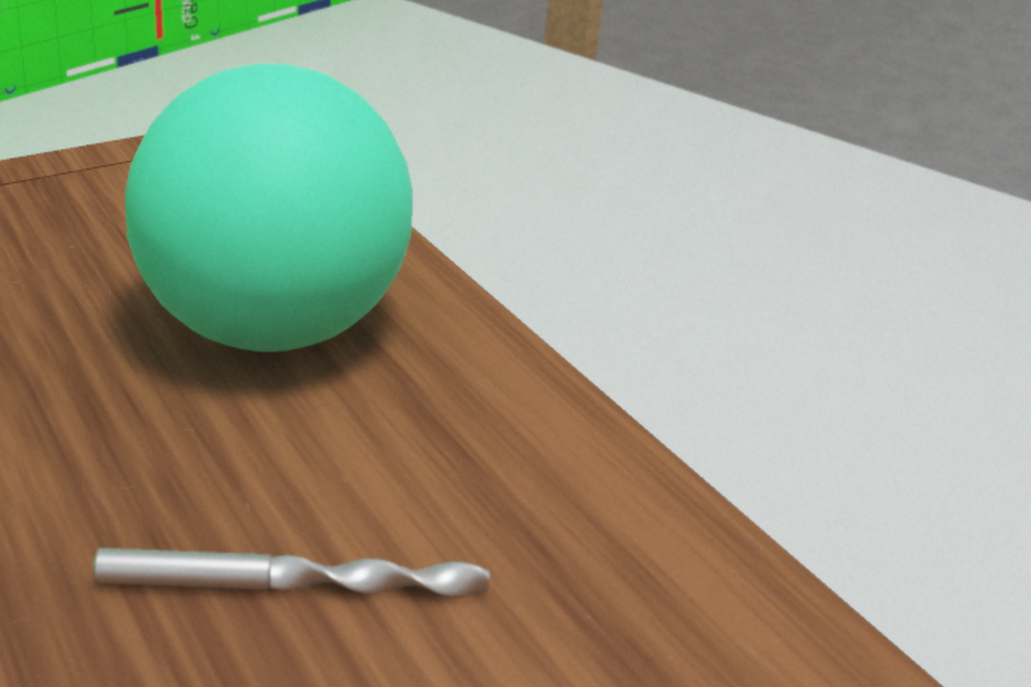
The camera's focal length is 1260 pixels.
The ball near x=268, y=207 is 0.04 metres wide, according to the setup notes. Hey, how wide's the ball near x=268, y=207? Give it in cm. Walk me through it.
Real span ~ 4.0 cm (given)
So the width is 4.0 cm.
